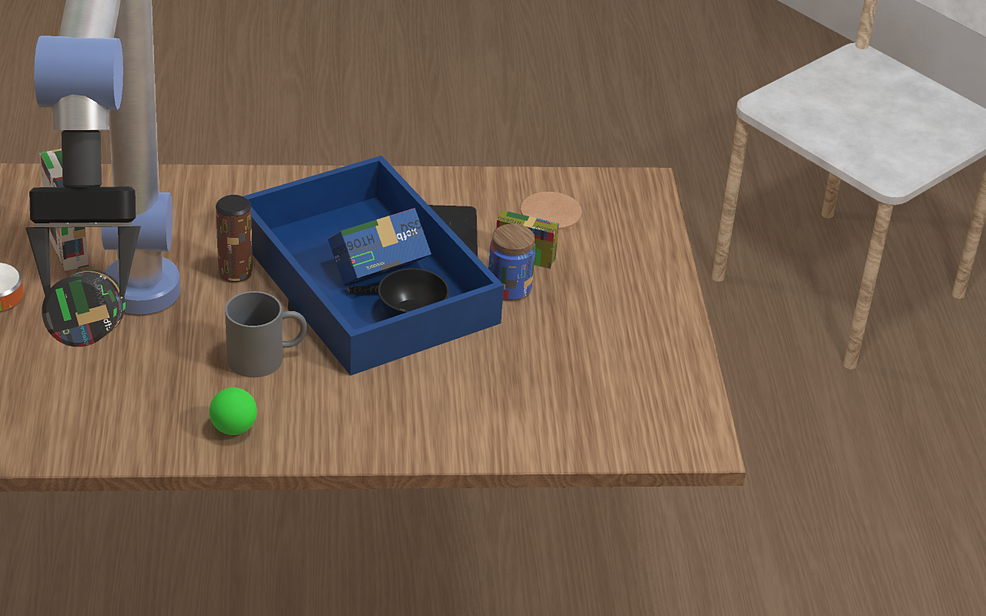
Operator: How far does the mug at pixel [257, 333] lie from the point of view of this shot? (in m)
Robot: approximately 2.84 meters
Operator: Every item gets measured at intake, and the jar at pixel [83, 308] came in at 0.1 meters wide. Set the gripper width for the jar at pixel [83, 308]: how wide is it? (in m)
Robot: 0.1 meters
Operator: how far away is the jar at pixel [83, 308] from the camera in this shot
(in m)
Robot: approximately 2.39 meters
